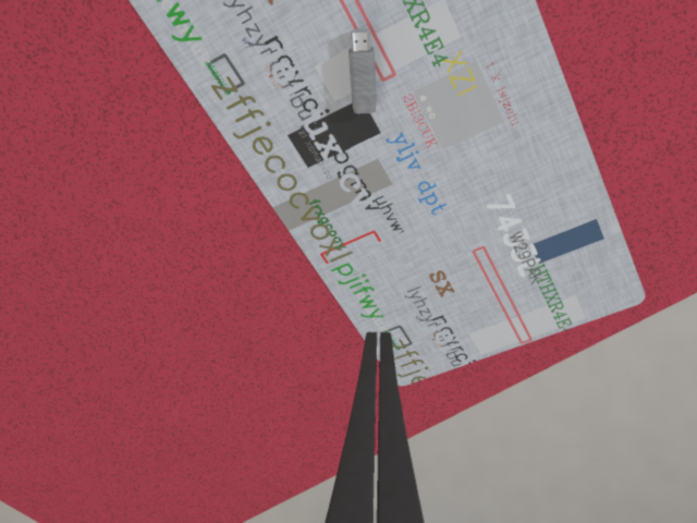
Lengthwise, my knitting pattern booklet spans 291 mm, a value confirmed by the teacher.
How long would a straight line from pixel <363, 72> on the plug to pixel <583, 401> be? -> Around 1444 mm.
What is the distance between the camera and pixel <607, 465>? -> Around 1760 mm.
